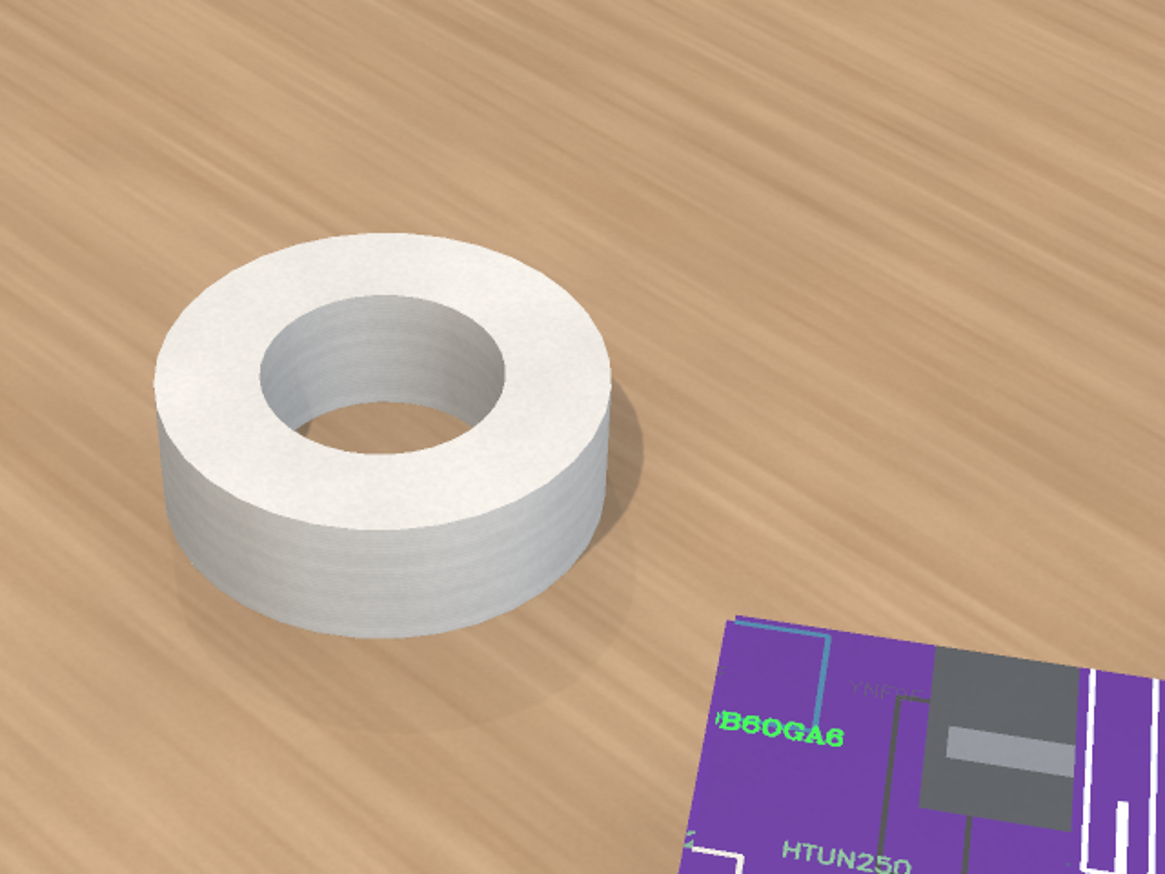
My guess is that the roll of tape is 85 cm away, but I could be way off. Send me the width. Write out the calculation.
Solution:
Distance from the camera ≈ 34.1 cm
Edges: (159, 436), (607, 436)
Apparent size = 607 - 159 = 448 px
Focal length ≈ 2690 px
Real size = distance from the camera · apparent size / focal length = 34.1 · 448 / 2690 = 5.7 cm
